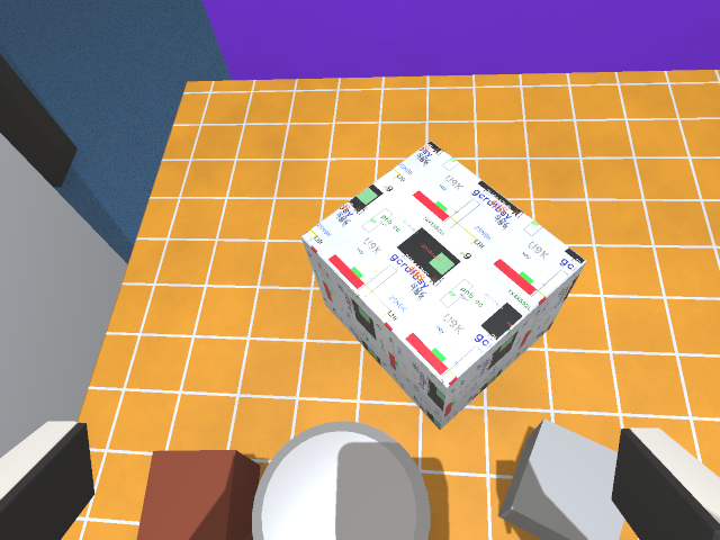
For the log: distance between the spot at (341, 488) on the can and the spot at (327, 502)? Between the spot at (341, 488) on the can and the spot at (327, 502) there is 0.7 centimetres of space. A string stretched from the spot at (341, 488) on the can to the spot at (327, 502) would measure 0.7 centimetres.
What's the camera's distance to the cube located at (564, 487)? Along the camera's viewing axis, the cube located at (564, 487) is 30.8 centimetres out.
